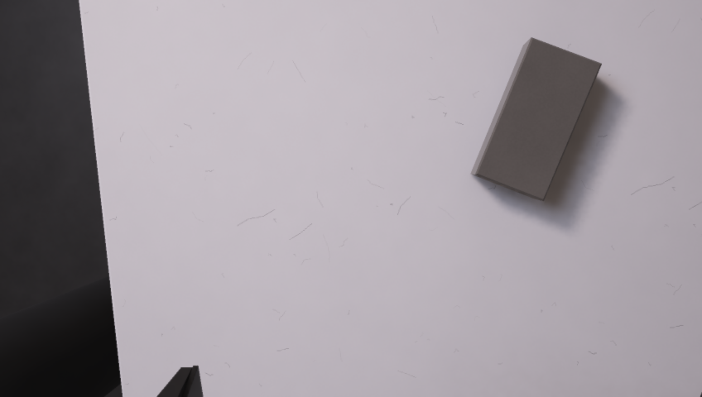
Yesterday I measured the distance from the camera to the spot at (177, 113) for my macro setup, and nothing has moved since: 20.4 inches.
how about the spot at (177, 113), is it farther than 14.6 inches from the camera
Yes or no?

Yes.

